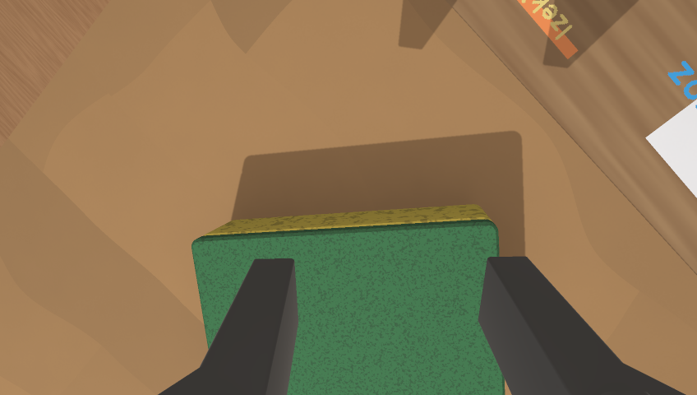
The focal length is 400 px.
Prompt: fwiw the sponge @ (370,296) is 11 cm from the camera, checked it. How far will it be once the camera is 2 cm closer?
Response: It works out to 9 cm.

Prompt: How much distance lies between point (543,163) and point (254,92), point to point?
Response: It comes to 9.3 cm.

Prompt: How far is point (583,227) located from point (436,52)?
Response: 7 cm

